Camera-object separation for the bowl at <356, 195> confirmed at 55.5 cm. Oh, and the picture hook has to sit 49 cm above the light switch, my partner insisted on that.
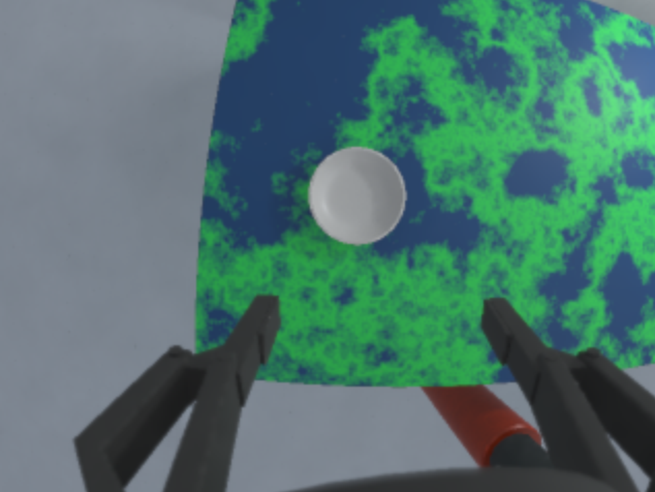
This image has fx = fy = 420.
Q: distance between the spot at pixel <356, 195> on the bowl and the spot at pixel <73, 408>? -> approximately 163.3 cm
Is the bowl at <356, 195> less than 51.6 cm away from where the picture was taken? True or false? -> false
